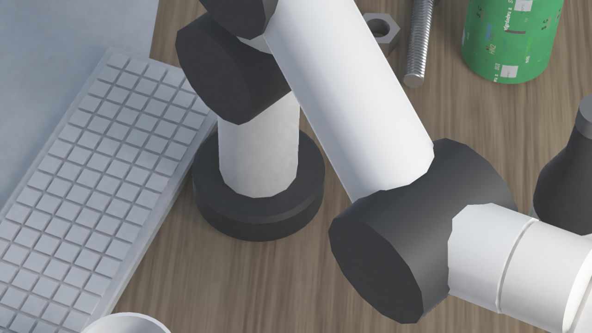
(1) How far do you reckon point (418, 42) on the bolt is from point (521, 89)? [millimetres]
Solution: Straight line: 106 mm.
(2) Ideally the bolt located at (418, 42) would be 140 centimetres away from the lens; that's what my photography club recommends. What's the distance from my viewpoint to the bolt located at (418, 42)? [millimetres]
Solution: 1311 mm from the camera.
